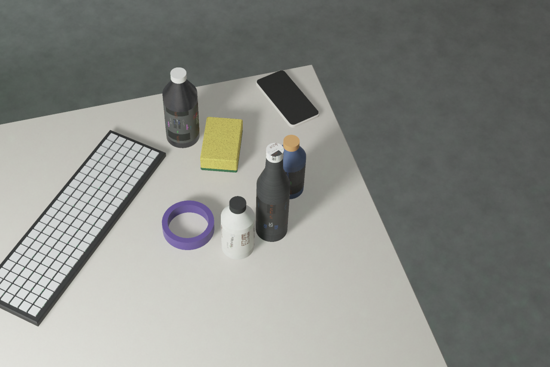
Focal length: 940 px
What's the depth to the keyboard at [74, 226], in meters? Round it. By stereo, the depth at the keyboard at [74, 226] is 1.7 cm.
It looks closer to 1.7 meters, so I'd double-check that 1.7 cm.
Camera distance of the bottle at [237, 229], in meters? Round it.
1.7 meters
